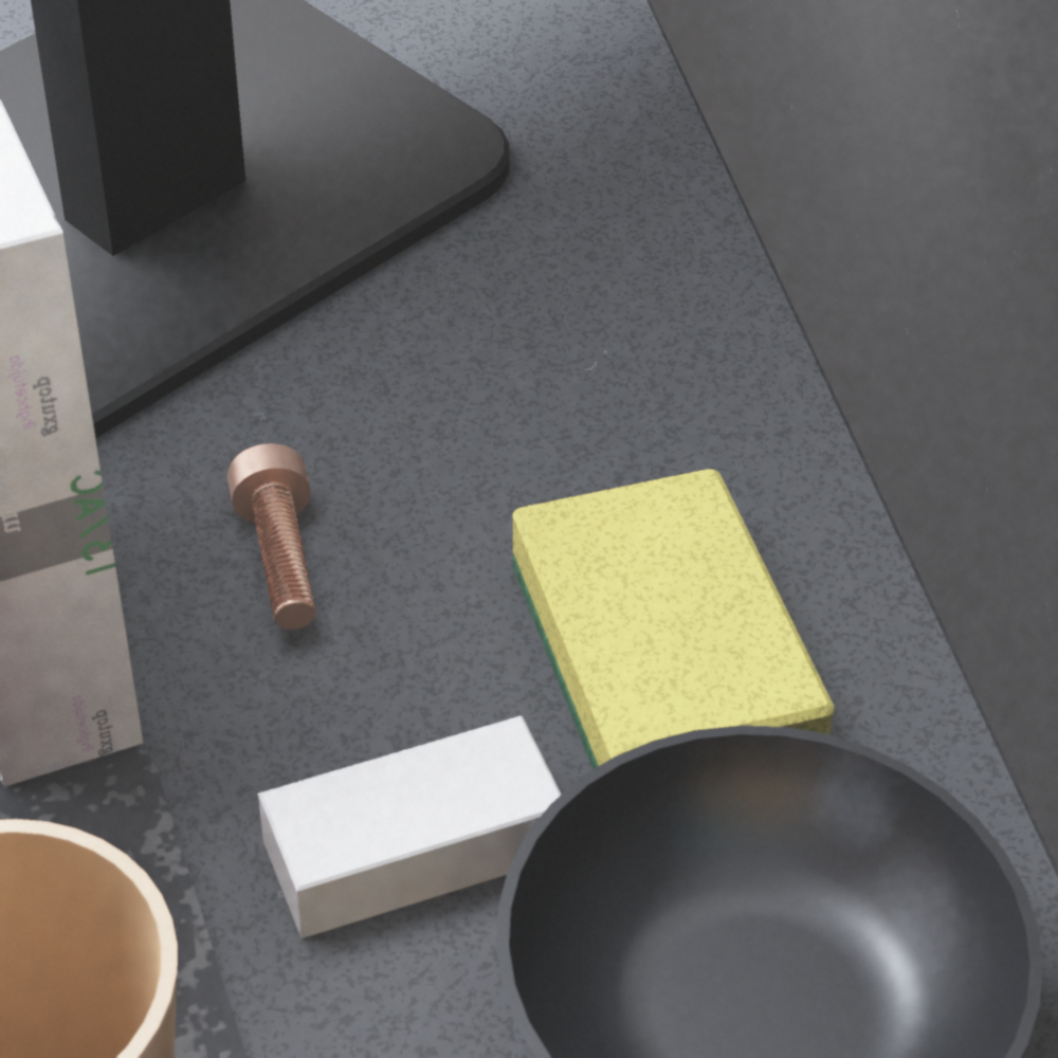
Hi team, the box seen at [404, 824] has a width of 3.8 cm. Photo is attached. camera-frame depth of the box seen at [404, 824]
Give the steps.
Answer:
Actual span: about 3.8 cm, as given
Opposite edges: (392, 754), (436, 896)
Apparent span = sqrt((436 - 392)^2 + (896 - 754)^2) = 149 px
Focal length: about 2550 px
Depth = focal length * actual span / apparent span = 2550 * 3.8 / 149 = 65.0 cm
